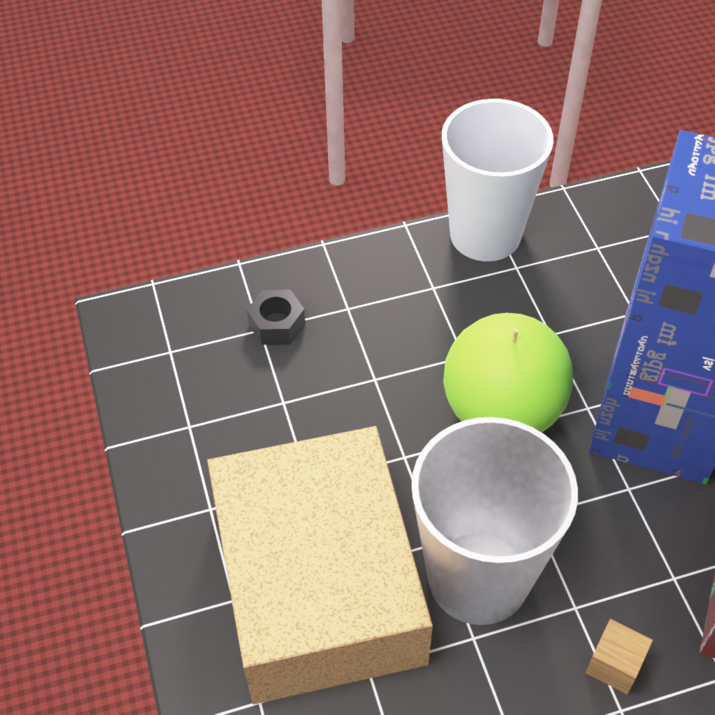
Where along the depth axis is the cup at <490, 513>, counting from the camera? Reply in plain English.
Looks like 62.9 cm.
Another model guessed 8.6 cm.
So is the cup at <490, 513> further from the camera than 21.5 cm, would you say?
yep
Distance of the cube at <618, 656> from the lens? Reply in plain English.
I'd estimate 58.1 cm.
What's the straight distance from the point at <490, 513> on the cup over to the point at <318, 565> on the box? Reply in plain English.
About 10.8 cm.
